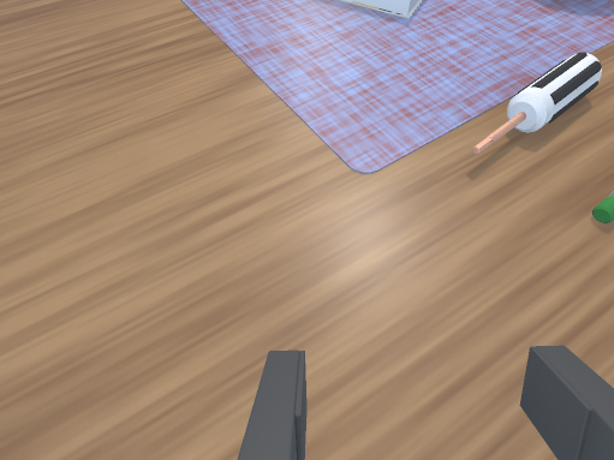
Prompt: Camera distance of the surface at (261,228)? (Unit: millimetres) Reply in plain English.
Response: About 170 mm from the camera.

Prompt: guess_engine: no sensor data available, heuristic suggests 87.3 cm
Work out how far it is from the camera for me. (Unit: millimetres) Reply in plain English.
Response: It's about 170 mm away.

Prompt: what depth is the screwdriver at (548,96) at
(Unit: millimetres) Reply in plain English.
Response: 185 mm or so.

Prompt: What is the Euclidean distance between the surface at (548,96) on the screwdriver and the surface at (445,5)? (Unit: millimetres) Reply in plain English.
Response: About 128 mm, straight-line.

